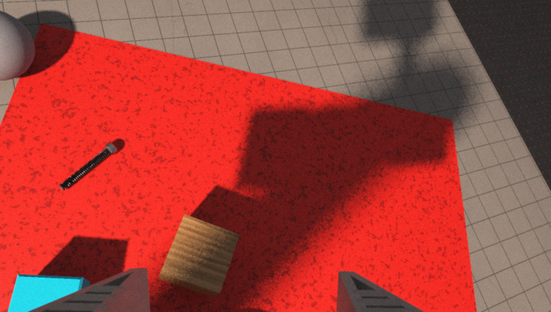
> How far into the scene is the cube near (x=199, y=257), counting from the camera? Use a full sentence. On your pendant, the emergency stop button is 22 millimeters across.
The camera depth at the cube near (x=199, y=257) is 206 millimeters.
